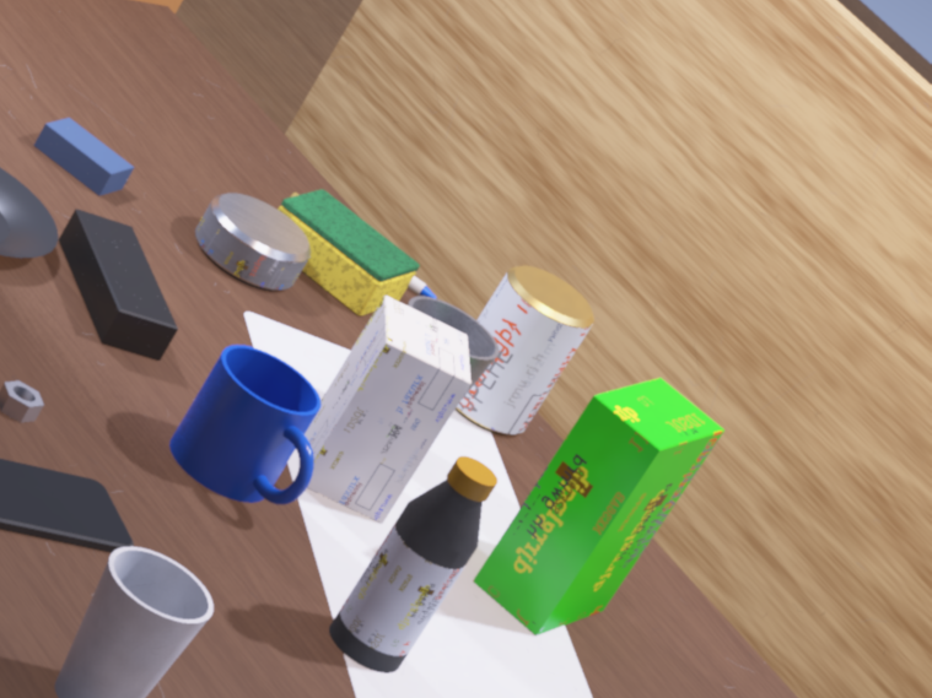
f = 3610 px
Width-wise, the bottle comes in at 0.05 meters.
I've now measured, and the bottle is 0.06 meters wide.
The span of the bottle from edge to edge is 0.06 meters.
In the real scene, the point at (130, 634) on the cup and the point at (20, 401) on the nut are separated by 0.38 meters, point to point.
